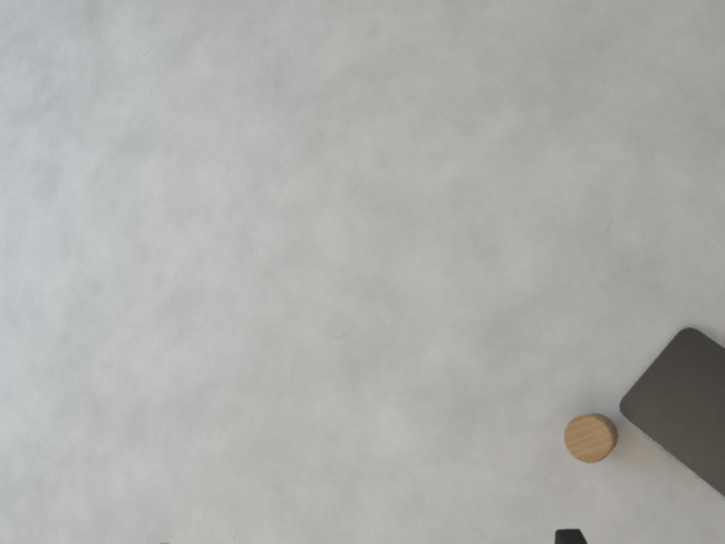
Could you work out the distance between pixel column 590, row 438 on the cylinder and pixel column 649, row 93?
24.1 centimetres

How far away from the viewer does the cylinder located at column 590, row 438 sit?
37.3 centimetres

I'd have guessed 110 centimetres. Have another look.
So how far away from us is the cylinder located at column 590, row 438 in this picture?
37.3 centimetres

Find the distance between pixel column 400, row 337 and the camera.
48.9 centimetres

